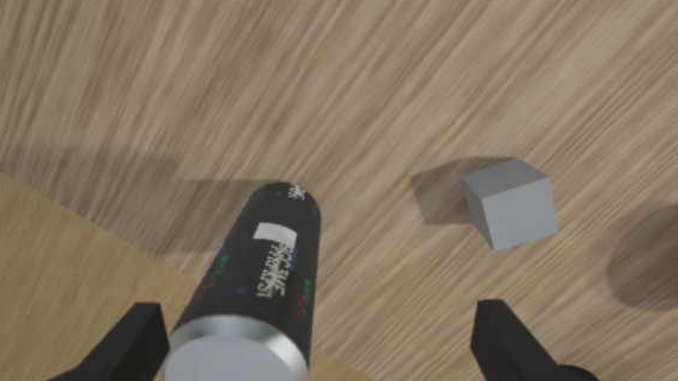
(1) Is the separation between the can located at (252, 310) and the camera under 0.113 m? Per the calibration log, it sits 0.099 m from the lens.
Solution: yes
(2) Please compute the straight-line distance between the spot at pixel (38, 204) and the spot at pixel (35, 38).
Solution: 0.923 m
